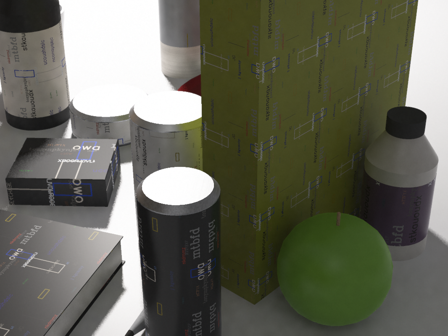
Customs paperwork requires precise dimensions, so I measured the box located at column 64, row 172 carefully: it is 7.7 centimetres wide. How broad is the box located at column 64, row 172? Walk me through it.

Physical span = 7.7 cm (given)
No estimate is needed, so the answer is 7.7 cm.
